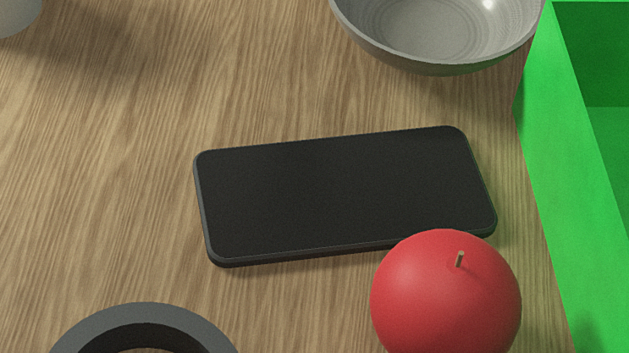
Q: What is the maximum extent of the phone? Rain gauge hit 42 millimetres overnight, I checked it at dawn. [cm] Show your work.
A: Distance ≈ 61.0 cm
Edges: (200, 211), (481, 178)
Span in pixels = √((481 − 200)² + (211 − 178)²) = 283 px
Focal length ≈ 1120 px
Physical span = distance × span in pixels / focal length = 61.0 × 283 / 1120 = 15.4 cm
